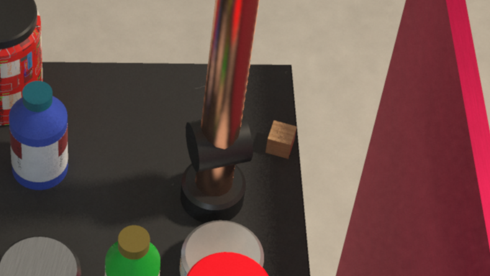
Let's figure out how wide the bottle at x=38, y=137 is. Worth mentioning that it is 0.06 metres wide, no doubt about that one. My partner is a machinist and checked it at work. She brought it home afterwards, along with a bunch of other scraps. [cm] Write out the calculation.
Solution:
Real size ≈ 6.0 cm (your figure)
There's nothing to calculate: the width is 6.0 cm.
